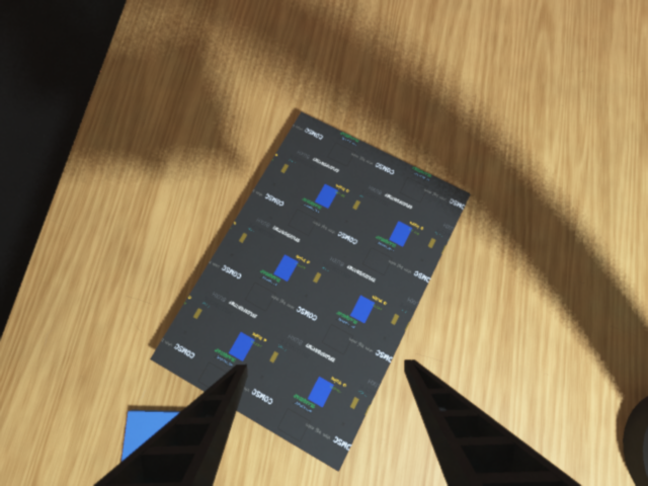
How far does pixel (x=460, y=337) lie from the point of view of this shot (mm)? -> 278 mm
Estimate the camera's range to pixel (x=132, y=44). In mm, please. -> 336 mm
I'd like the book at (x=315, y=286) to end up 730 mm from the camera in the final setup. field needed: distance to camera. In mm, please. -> 273 mm
